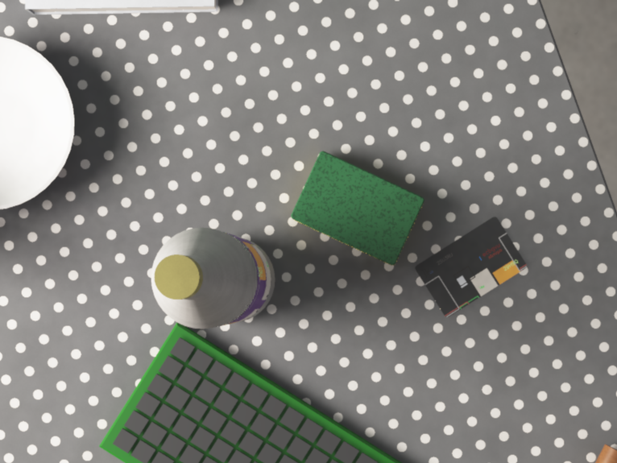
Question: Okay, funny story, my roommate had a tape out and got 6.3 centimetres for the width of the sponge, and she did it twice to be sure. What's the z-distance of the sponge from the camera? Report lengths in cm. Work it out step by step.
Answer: Actual span = 6.3 cm, as given
Edge pixels: (342, 241), (373, 174)
Span in pixels = √((373 - 342)² + (241 - 174)²) = 74 px
Focal length ≈ 1320 px
Depth = focal length × actual span / span in pixels = 1320 × 6.3 / 74 = 112.4 cm
